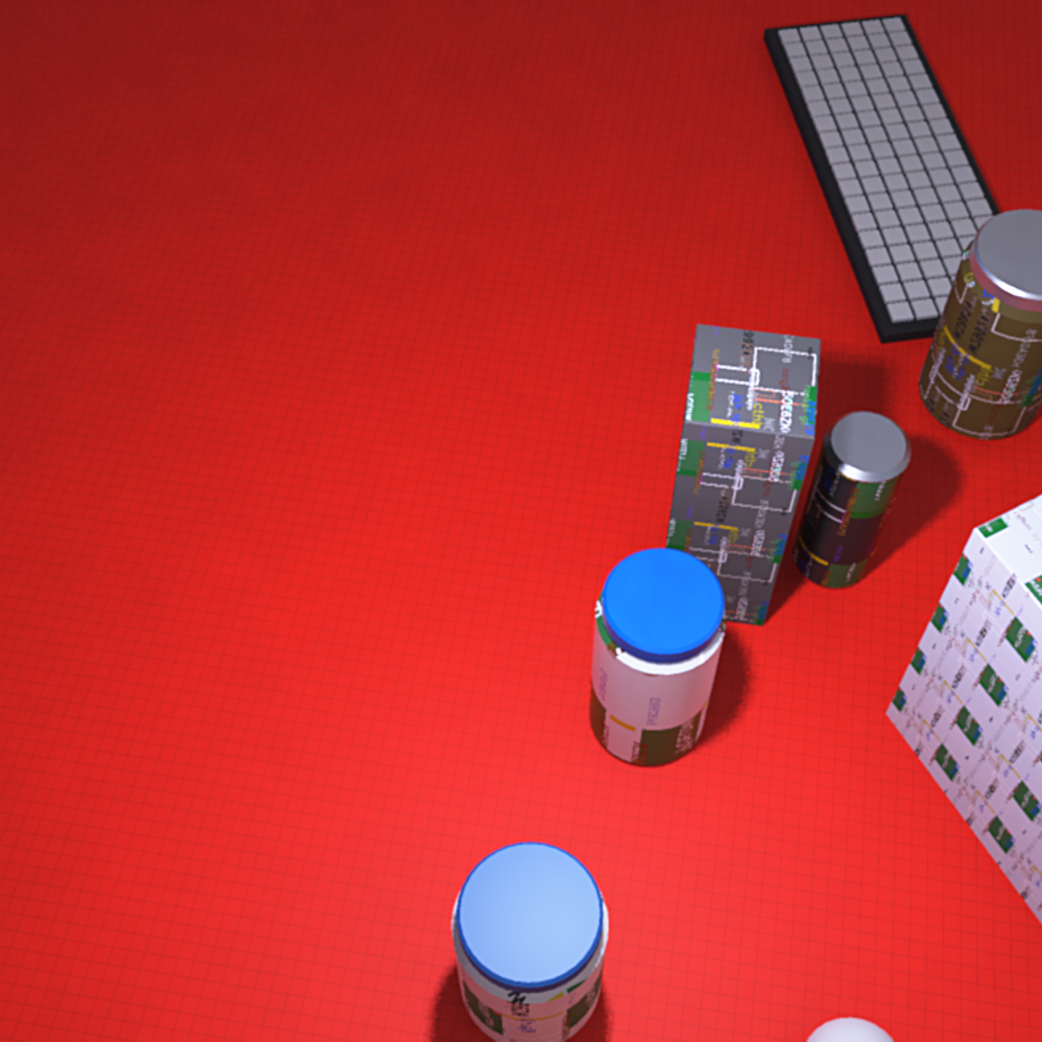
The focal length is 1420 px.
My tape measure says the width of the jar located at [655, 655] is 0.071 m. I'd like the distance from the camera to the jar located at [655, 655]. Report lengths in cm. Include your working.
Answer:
Actual size: about 7.1 cm (as stated)
Edge pixels: (592, 651), (716, 660)
Size in the image = sqrt((716 - 592)^2 + (660 - 651)^2) = 124 px
Distance = focal length * actual size / size in the image = 1420 * 7.1 / 124 = 81.3 cm
